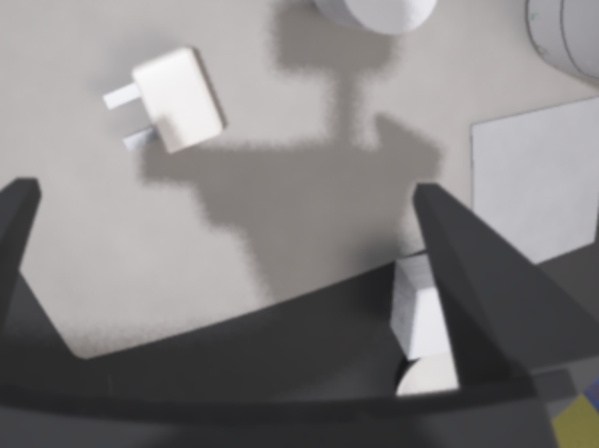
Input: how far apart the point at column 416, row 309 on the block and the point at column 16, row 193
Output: About 21 cm.
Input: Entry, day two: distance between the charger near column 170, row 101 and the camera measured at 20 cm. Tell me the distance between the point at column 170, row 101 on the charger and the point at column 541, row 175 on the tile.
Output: About 21.8 cm.
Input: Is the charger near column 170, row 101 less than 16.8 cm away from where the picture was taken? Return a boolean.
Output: False
